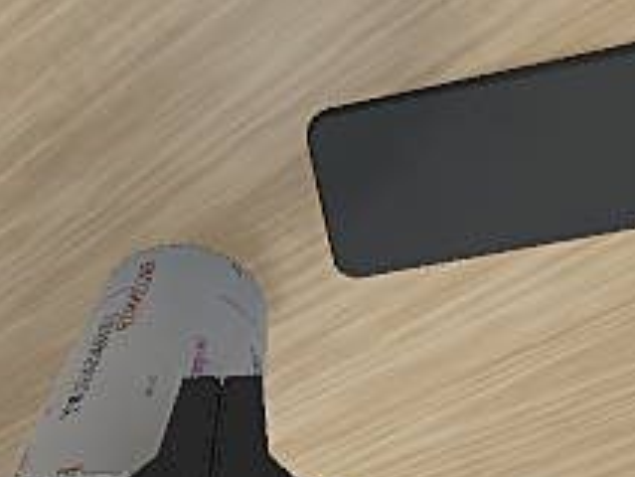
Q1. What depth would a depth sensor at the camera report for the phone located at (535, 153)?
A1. 20 cm

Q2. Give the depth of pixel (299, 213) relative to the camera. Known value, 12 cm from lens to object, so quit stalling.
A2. 12 cm

